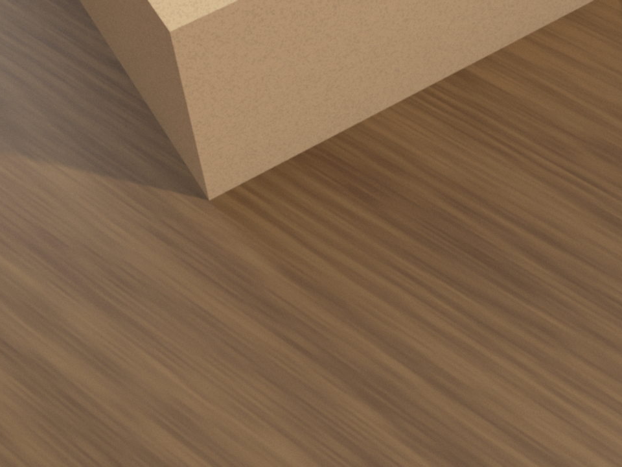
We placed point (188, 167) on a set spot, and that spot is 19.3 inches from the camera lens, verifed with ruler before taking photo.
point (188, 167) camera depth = 19.3 inches.
